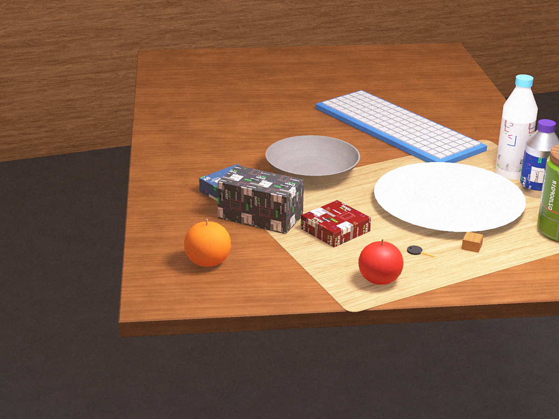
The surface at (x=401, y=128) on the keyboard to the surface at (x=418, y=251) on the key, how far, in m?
0.45 meters
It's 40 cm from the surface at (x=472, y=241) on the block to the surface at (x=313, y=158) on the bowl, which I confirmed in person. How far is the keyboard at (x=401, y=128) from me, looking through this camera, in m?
1.93 meters
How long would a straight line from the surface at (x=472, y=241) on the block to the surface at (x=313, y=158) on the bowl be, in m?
0.4 meters
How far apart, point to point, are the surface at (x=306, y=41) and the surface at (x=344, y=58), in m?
1.61 meters
